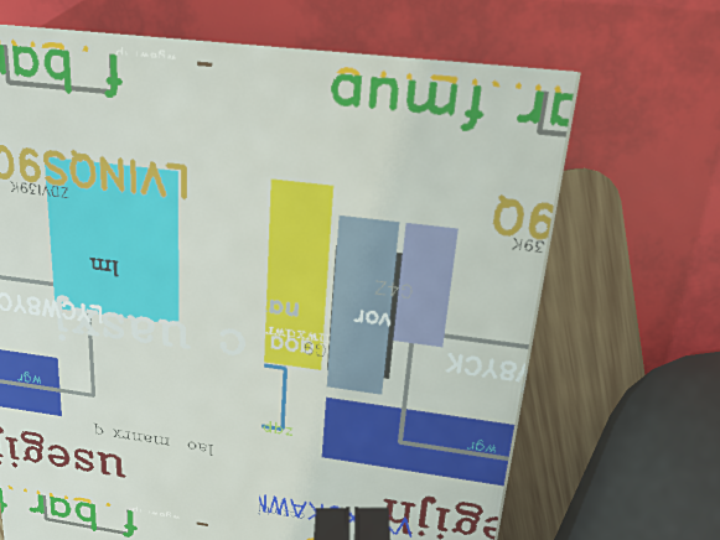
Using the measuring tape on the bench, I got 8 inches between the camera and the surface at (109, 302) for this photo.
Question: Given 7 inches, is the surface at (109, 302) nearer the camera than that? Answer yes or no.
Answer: no

